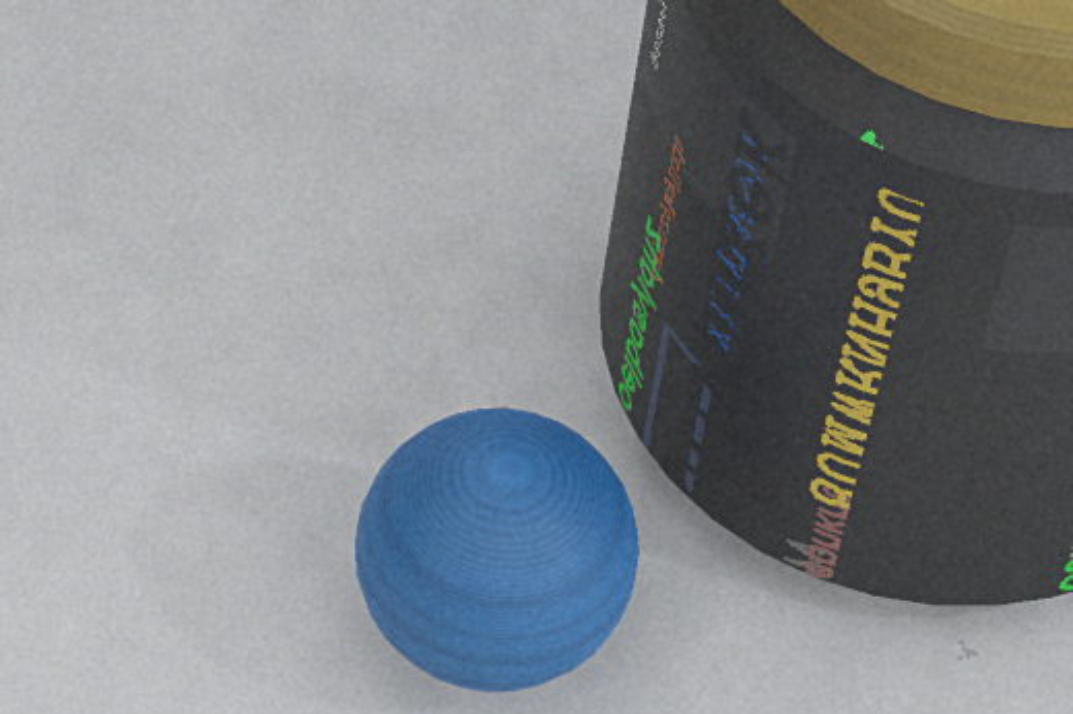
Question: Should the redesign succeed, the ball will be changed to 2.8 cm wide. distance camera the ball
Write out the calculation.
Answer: Physical size ~ 3.3 cm
Endpoints: (355, 549), (638, 549)
Size in pixels = 638 - 355 = 283 px
Focal length ~ 5040 px
Depth = focal length * physical size / size in pixels = 5040 * 3.3 / 283 = 58.8 cm
